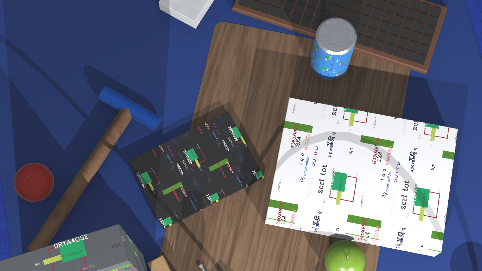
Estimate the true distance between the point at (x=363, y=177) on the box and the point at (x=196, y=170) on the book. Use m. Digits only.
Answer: 0.28
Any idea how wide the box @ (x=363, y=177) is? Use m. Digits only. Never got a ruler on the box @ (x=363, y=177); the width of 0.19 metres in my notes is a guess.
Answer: 0.28
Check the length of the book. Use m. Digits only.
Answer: 0.19
